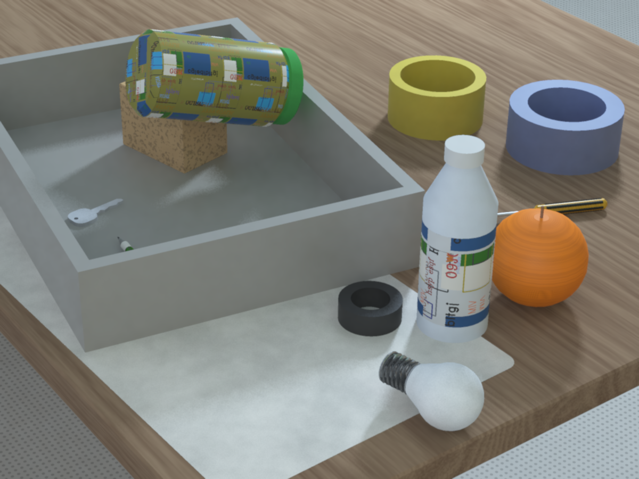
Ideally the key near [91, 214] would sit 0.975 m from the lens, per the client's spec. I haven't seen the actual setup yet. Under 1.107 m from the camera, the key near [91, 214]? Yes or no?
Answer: No
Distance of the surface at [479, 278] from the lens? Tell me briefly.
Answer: 1.128 m, roughly.
